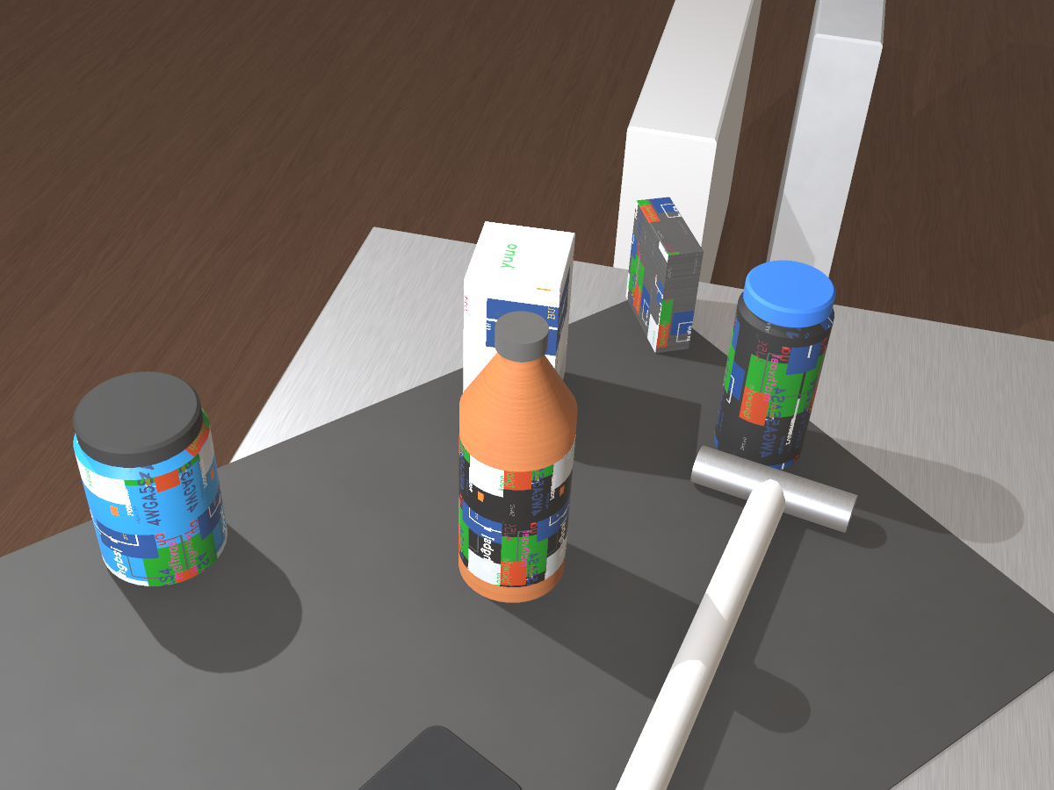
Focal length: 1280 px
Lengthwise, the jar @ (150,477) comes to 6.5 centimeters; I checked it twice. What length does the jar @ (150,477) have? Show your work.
Physical size = 6.5 cm (your figure)
So the length is 6.5 cm.
